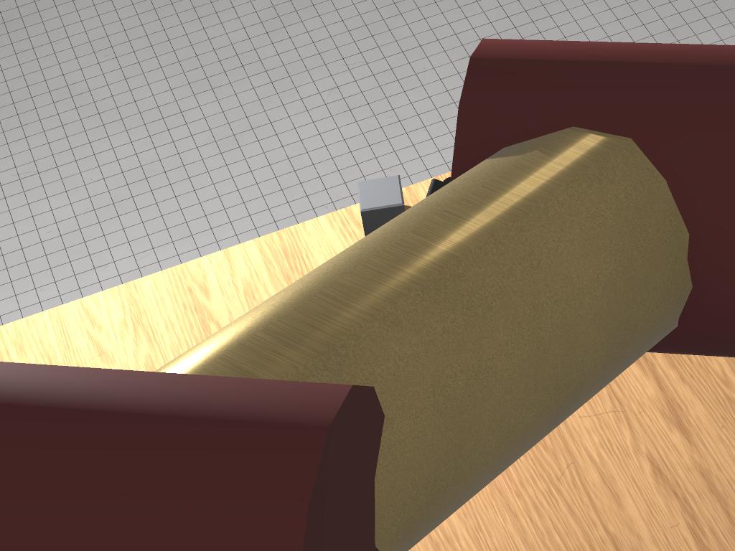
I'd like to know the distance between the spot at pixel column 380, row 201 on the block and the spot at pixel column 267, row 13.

48.9 inches.

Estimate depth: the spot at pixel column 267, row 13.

93.6 inches.

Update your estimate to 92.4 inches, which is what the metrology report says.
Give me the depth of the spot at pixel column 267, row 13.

92.4 inches.

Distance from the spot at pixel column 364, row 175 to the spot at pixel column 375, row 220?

38.7 inches.

